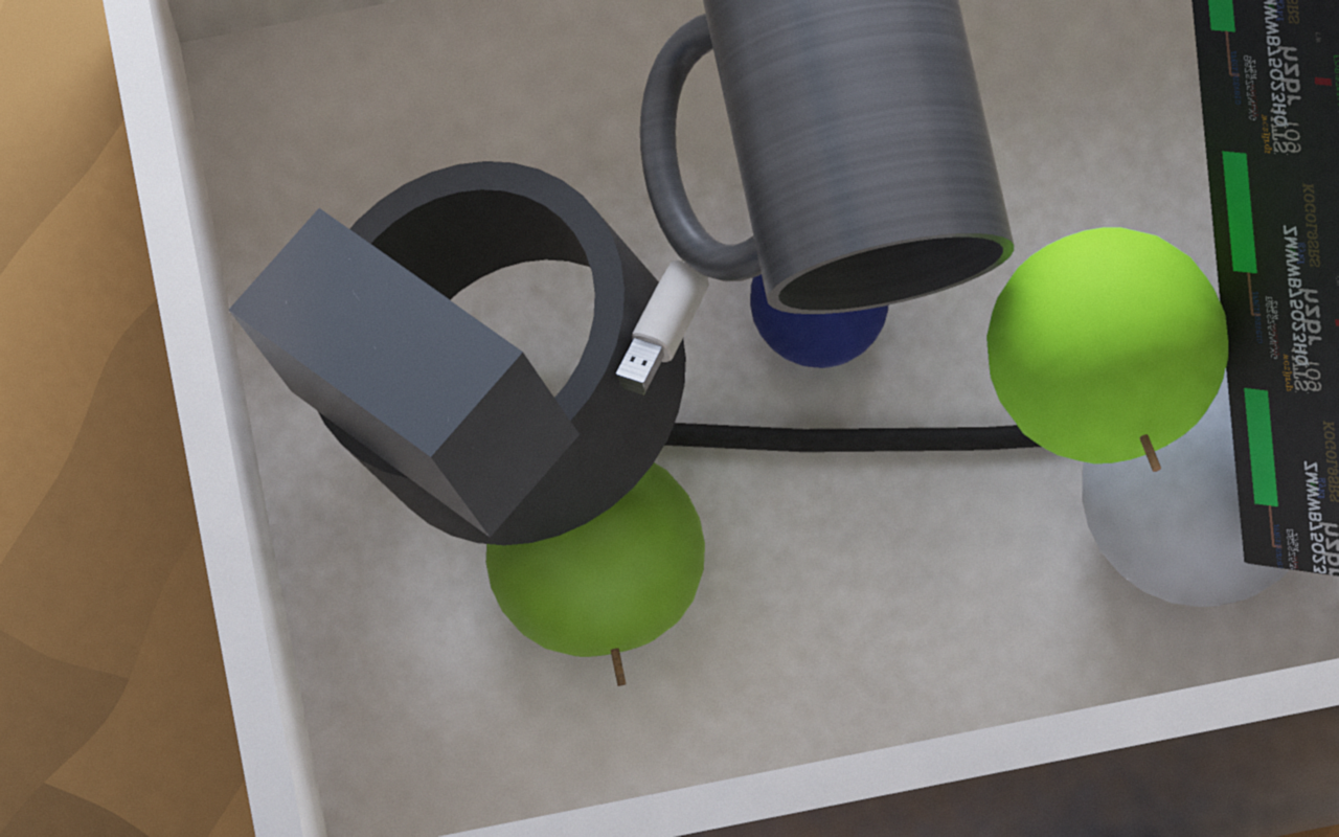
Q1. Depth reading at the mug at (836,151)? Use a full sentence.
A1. The range from the camera to the mug at (836,151) is 4.9 ft.

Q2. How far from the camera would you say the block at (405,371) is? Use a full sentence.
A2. Along the camera's viewing axis, the block at (405,371) is 4.9 ft out.

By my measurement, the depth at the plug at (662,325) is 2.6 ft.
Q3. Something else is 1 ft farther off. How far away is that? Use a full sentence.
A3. It works out to 3.6 ft.

